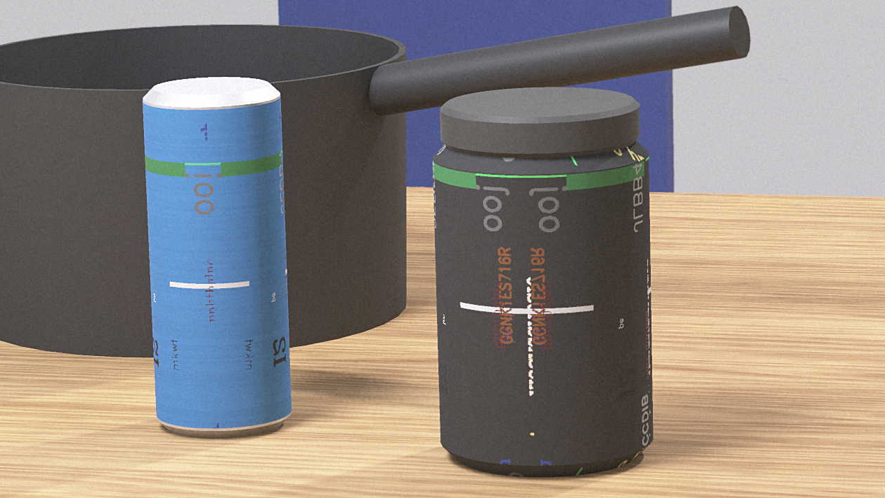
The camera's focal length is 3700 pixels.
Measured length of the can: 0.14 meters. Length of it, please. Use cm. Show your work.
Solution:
True size ≈ 14.0 cm (from the question)
No estimate is needed, so the answer is 14.0 cm.
